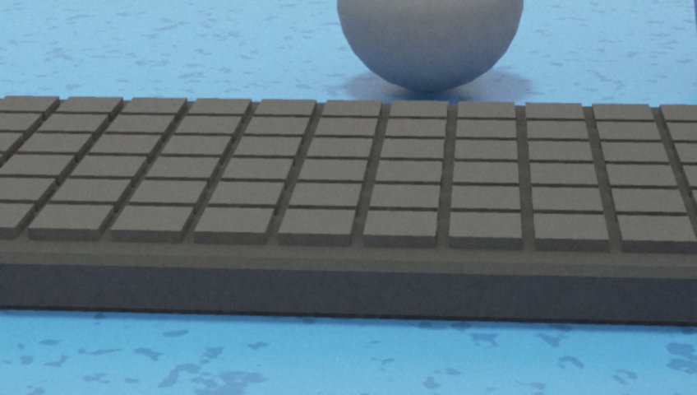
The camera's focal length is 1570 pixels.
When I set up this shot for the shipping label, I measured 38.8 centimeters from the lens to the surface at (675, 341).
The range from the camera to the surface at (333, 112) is 51.3 centimeters.
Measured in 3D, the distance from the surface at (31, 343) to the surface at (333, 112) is 15.7 centimeters.
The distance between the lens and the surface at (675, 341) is 38.8 centimeters.
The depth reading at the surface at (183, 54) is 67.3 centimeters.
